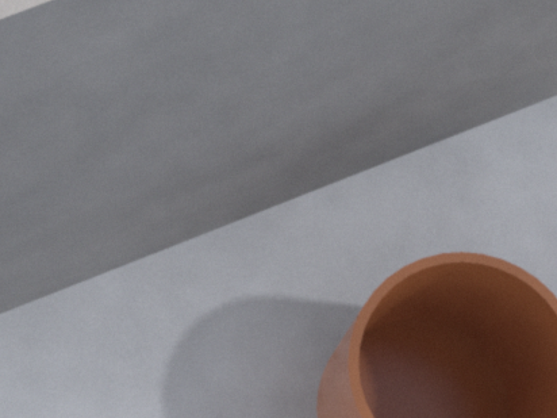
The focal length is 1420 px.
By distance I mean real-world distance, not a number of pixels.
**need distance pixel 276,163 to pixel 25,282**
around 9 centimetres

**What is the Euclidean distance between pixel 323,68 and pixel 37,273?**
around 12.7 centimetres

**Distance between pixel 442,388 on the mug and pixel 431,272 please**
around 7.2 centimetres

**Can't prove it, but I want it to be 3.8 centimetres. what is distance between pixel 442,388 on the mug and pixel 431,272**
around 7.2 centimetres

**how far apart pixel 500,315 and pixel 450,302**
around 1.8 centimetres

